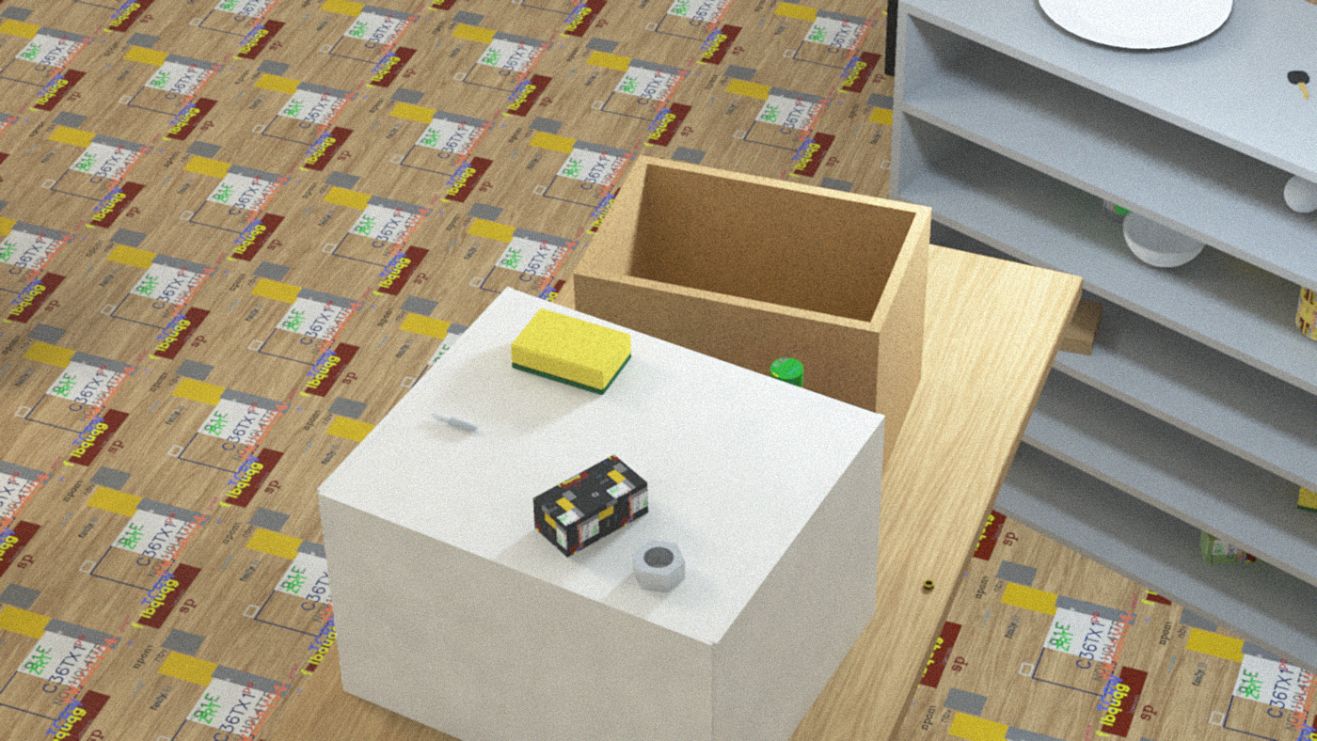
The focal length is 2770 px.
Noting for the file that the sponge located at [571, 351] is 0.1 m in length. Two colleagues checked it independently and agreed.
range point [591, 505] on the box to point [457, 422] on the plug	0.19 m
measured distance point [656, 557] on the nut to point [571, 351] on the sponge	0.26 m
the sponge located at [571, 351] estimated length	0.1 m
